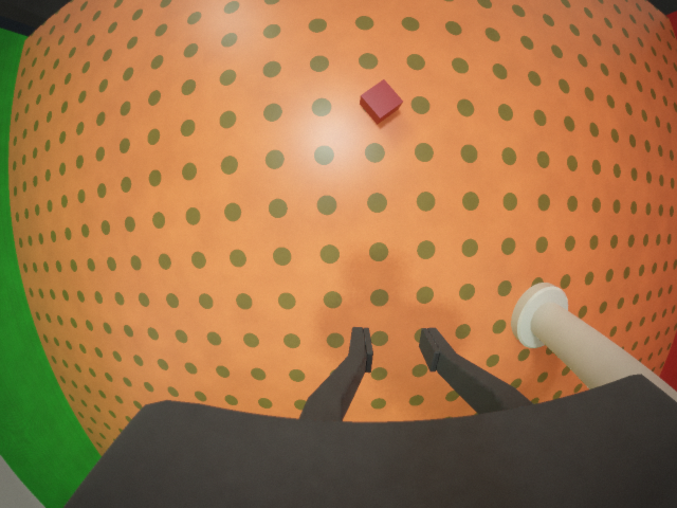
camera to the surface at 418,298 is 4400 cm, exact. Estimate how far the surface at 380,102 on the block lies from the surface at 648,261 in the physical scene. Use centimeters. 53.8 cm
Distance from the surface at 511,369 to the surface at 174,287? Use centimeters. 48.2 cm
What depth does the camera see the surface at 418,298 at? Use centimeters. About 32.4 cm, going by the photo. Is 4400 cm a typo?
